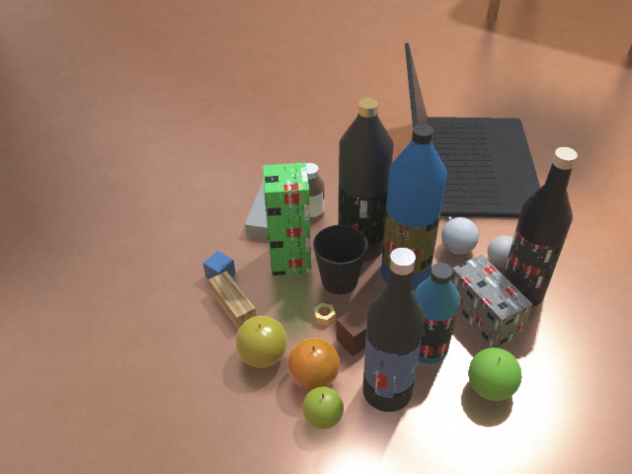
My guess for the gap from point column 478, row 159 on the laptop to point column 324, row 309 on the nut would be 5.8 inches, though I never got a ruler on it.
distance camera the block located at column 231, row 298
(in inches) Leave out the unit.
43.6
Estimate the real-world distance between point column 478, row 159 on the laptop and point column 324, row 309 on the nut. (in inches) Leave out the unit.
20
